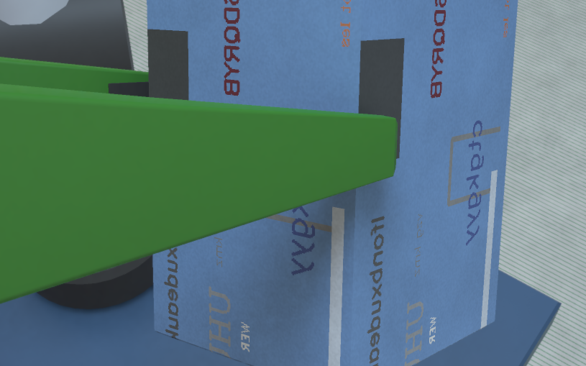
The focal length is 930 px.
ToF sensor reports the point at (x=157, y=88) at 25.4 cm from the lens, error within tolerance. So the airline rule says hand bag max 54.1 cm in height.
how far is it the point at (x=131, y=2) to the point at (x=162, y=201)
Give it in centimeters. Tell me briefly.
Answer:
Straight line: 215.1 cm.
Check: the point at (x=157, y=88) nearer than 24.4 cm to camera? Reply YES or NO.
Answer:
NO
